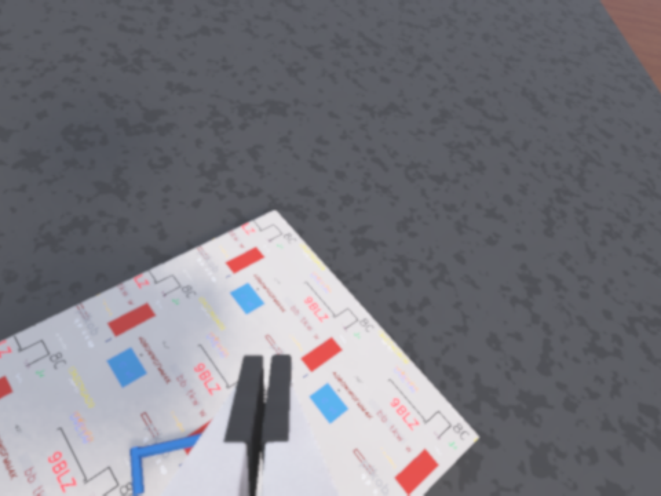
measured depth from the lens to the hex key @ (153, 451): 17.1 centimeters
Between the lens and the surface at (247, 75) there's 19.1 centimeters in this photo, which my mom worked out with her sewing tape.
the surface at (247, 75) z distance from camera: 19.1 centimeters
